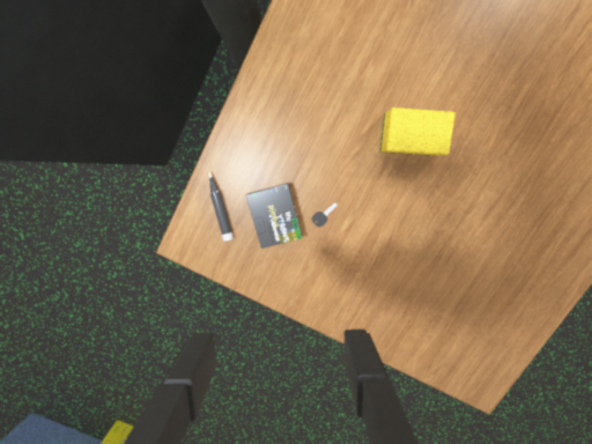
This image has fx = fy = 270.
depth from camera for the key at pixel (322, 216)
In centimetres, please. ~46.3cm
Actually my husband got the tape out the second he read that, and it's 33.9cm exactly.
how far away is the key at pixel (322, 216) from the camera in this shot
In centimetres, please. 33.9cm
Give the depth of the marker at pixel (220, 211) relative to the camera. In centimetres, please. ~32.6cm
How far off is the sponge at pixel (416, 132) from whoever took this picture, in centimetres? ~29.7cm
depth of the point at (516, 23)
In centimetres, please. ~30.2cm
